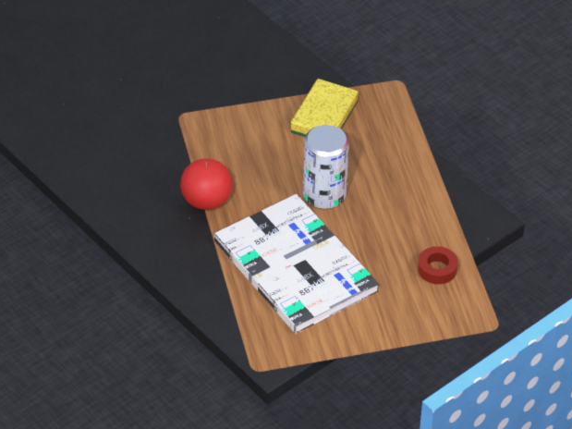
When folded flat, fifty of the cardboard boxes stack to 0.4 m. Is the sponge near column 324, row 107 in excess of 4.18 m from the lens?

no

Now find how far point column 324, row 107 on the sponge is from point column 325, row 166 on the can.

approx. 0.21 m

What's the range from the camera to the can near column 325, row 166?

approx. 3.34 m

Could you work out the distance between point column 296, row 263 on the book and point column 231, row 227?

approx. 0.12 m

